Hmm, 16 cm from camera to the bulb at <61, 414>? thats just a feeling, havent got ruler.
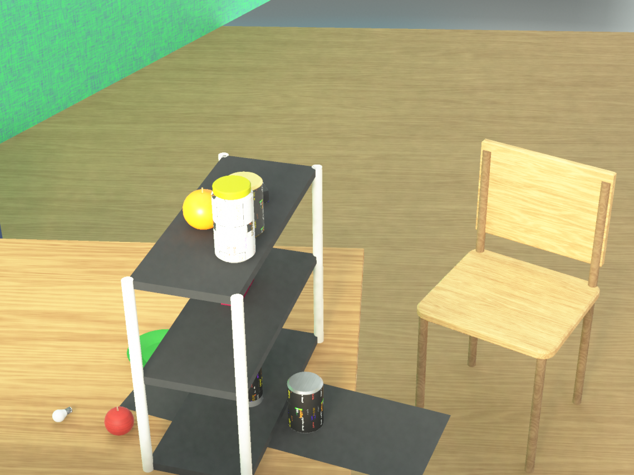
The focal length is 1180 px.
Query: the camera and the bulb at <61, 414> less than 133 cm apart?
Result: No.
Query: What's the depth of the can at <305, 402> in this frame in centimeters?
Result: 239 cm.
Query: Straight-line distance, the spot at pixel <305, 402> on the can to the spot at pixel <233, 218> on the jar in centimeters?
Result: 48 cm.
